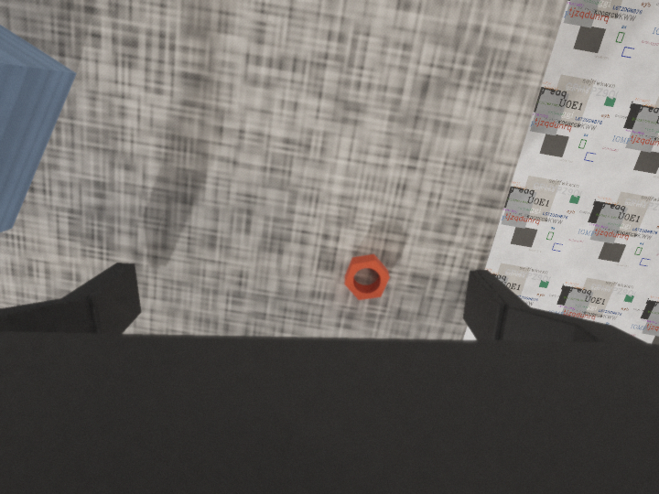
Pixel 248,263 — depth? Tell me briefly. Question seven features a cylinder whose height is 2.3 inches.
5.6 inches.

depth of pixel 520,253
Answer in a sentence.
It's 35.6 inches away.

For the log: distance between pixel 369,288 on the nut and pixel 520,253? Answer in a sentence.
I get 34 inches.

